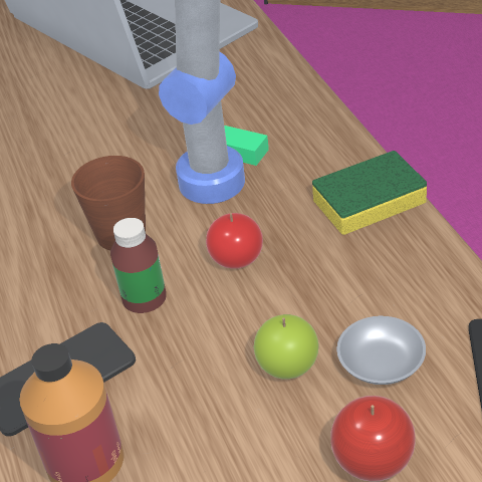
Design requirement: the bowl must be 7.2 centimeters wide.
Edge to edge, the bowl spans 8.5 centimeters.
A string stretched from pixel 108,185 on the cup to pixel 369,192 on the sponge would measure 29.3 centimeters.
